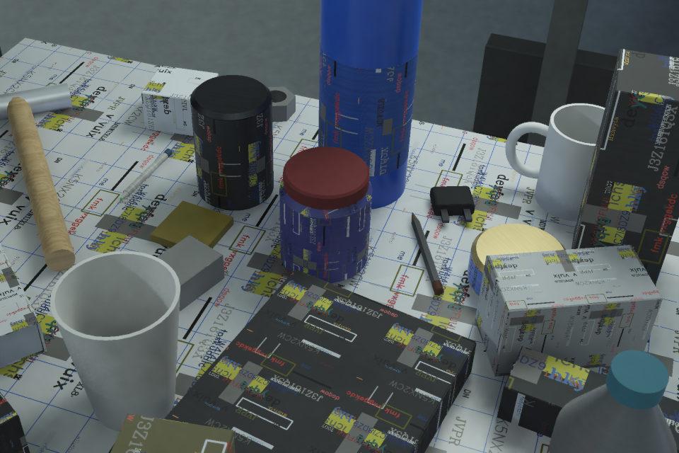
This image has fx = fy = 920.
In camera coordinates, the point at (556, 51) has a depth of 203.4 centimetres.
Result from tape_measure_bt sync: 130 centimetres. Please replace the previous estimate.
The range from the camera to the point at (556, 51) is 130 centimetres.
